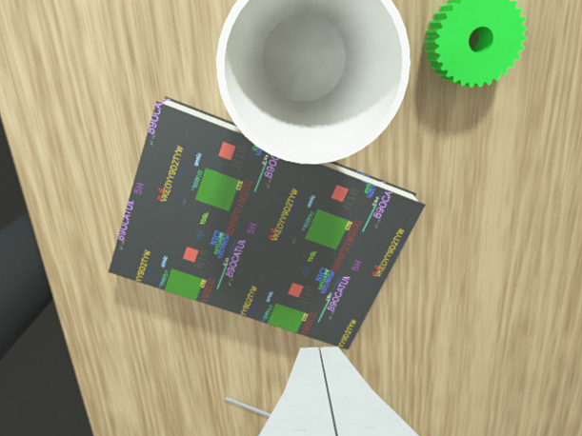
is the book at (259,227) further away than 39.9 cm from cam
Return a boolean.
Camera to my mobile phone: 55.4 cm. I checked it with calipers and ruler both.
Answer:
False.
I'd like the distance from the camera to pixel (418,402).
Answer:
37.2 cm.
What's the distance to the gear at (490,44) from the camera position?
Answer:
25.6 cm.
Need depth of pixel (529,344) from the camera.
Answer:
35.3 cm.
